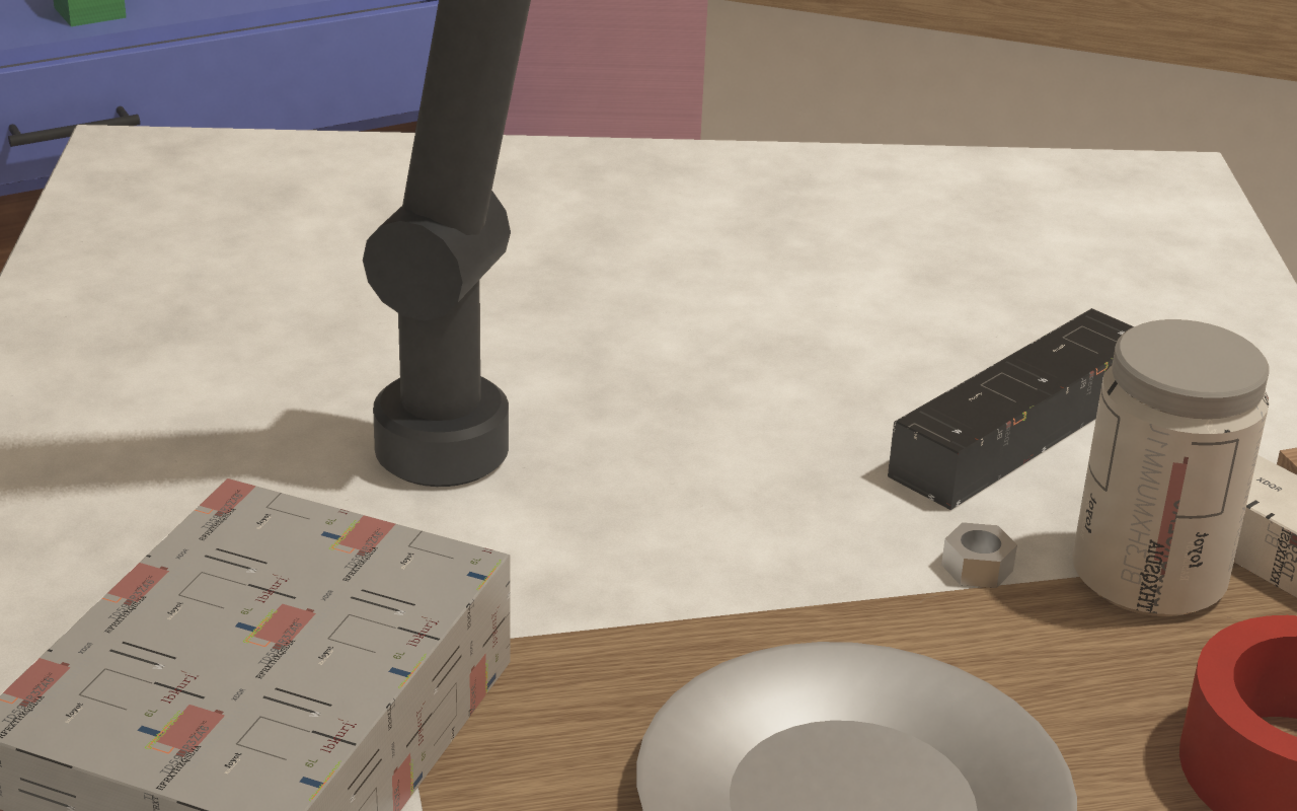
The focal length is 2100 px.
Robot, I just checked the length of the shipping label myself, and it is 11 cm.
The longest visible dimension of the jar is 15 cm.
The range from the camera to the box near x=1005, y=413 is 115 cm.
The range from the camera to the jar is 101 cm.
